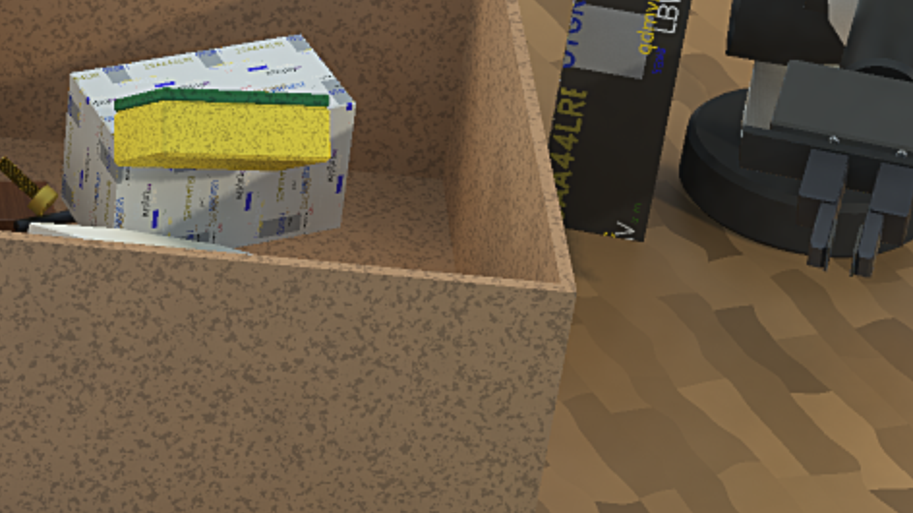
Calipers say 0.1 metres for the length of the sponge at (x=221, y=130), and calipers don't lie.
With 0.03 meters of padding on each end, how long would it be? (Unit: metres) 0.16 meters
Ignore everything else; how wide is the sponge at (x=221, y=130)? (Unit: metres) 0.04 meters
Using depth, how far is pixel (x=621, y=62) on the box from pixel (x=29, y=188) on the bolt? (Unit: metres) 0.33 meters
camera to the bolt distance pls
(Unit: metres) 1.77 meters
